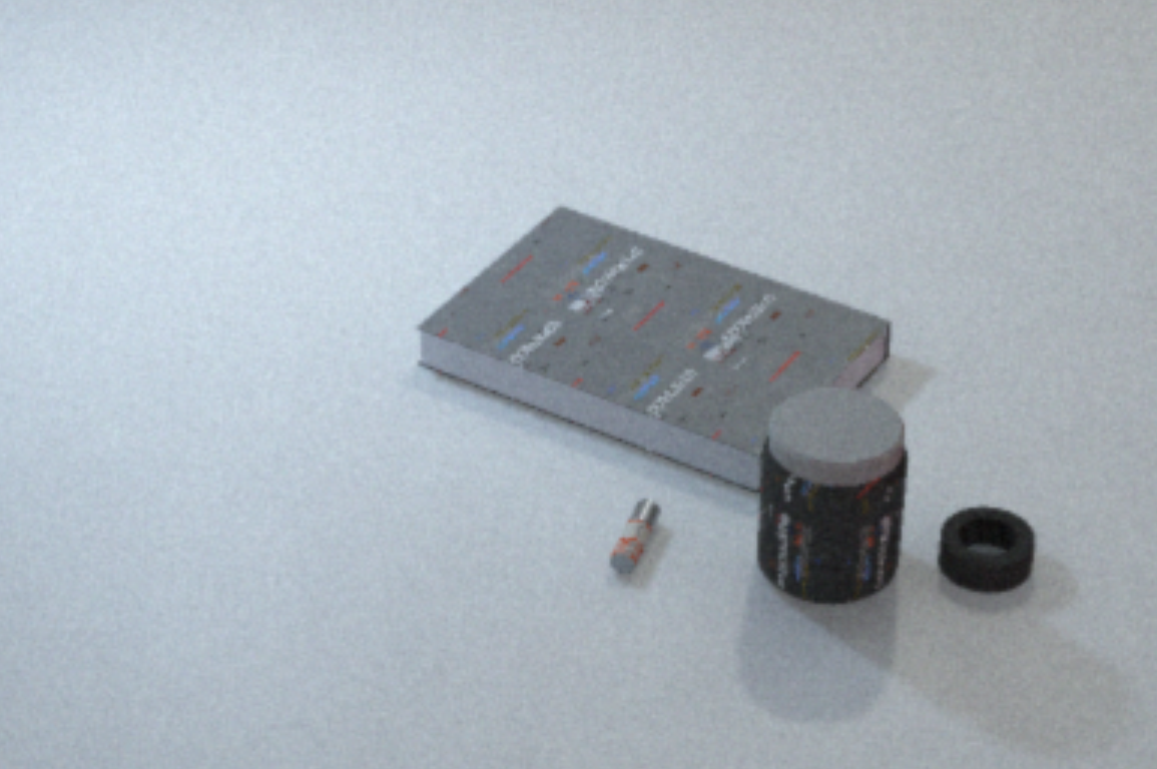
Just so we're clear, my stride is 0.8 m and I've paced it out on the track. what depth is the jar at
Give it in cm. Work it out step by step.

Real span ~ 11.2 cm
Edges: (826, 603), (838, 390)
Span in the image = sqrt((838 - 826)**2 + (603 - 390)**2) = 213 px
Focal length ~ 3120 px
Depth = focal length * real span / span in the image = 3120 * 11.2 / 213 = 164.1 cm
